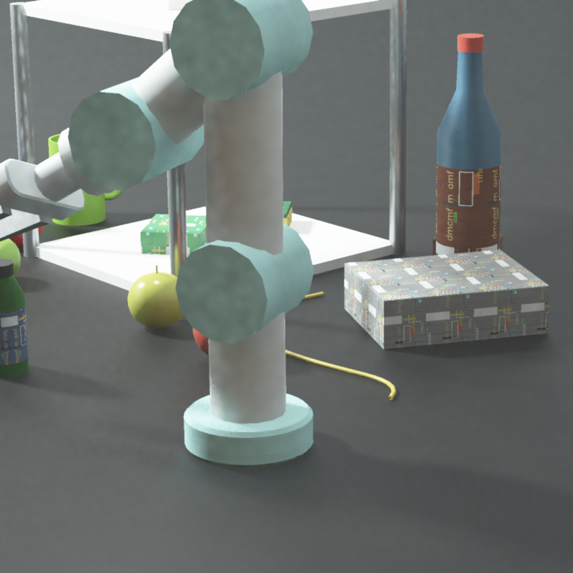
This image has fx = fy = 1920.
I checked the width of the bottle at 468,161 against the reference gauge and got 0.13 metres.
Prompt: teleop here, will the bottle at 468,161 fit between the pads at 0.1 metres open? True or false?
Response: False.

